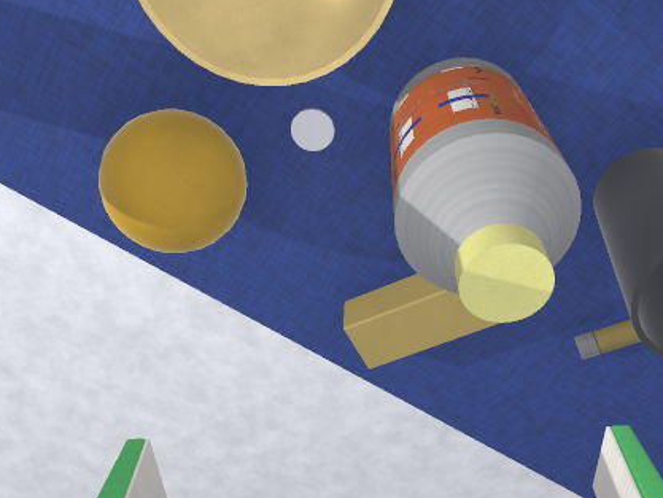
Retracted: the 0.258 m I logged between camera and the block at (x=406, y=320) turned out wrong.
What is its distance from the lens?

Around 0.349 m.

